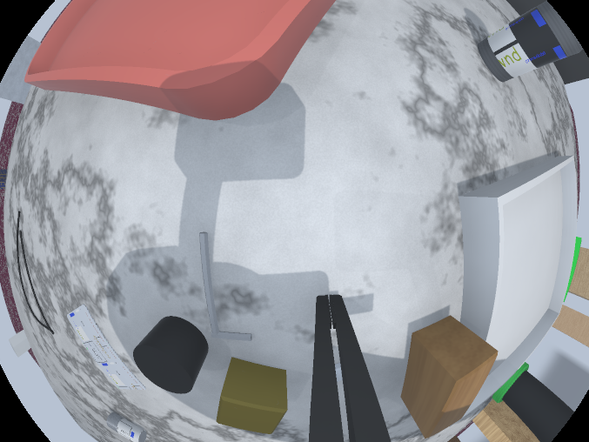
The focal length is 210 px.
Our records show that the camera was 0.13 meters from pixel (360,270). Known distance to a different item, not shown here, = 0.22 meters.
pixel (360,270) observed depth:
0.13 meters
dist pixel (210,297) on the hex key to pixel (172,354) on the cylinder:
0.048 meters
